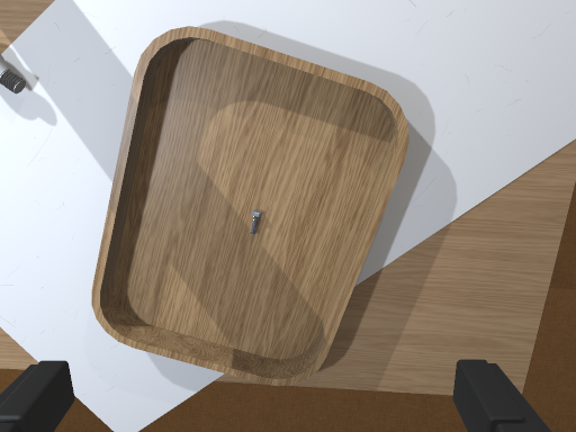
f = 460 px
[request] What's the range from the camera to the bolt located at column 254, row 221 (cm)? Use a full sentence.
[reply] The camera depth at the bolt located at column 254, row 221 is 40.9 cm.
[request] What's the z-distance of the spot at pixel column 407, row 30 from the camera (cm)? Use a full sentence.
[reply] Measured from the camera, the spot at pixel column 407, row 30 is 36.5 cm away.
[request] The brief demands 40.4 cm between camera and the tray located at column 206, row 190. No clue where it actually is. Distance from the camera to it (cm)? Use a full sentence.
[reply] The camera sees the tray located at column 206, row 190 at a depth of 40.7 cm.
